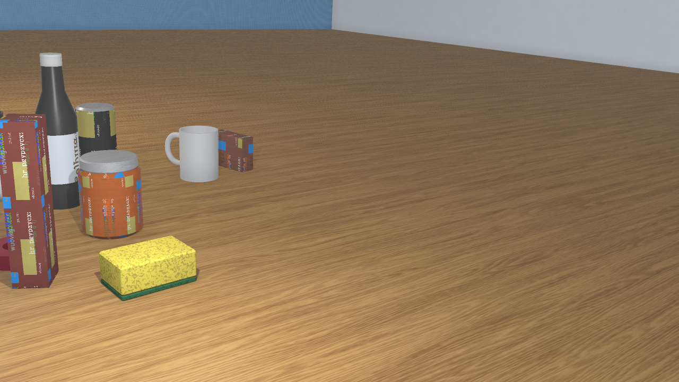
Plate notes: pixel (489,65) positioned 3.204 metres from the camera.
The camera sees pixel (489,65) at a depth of 3.204 metres.
